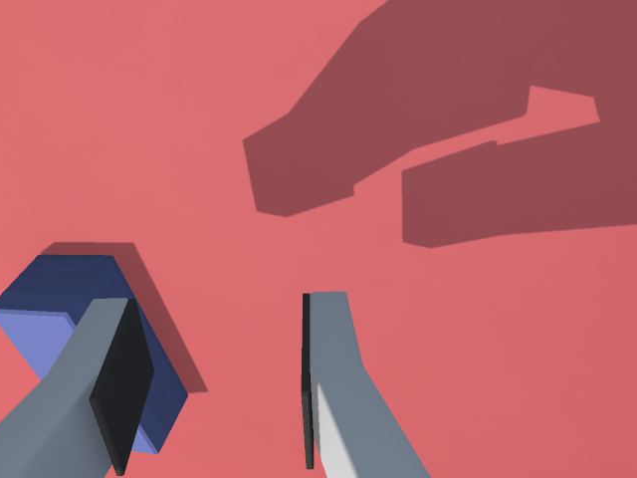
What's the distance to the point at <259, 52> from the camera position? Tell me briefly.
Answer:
The point at <259, 52> is at a depth of 0.133 m.
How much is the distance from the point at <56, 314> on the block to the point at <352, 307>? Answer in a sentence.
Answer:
Between the point at <56, 314> on the block and the point at <352, 307>, the distance is 0.086 m.
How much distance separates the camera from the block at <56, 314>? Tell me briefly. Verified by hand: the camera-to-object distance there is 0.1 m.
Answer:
The depth at the block at <56, 314> is 0.1 m.
